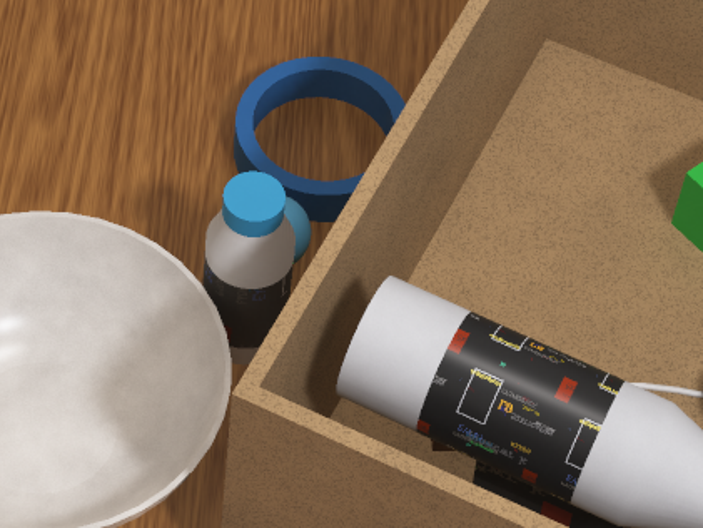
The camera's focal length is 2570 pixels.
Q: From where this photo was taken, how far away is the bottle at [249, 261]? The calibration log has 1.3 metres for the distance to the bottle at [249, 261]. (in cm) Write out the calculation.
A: Depth ≈ 130.0 cm (given)
Answer: 130.0 cm
